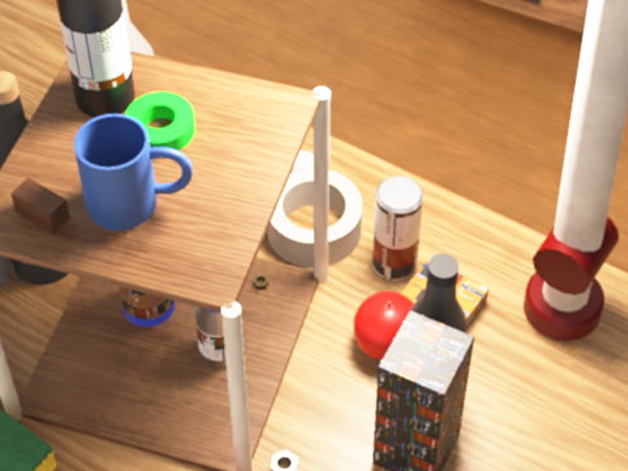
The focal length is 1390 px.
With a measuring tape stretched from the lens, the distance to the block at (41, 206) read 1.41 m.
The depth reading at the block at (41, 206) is 1.41 m.
